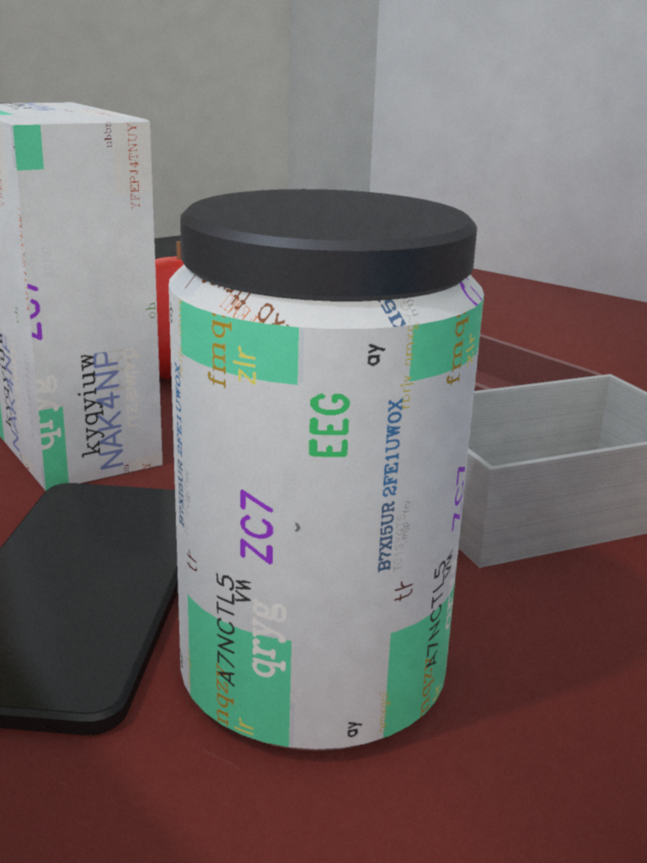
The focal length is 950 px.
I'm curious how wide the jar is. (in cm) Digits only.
8.3
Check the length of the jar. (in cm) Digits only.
16.6
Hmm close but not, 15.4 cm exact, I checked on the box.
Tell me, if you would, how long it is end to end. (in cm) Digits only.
15.4
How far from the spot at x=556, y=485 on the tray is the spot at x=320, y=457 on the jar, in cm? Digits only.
16.2
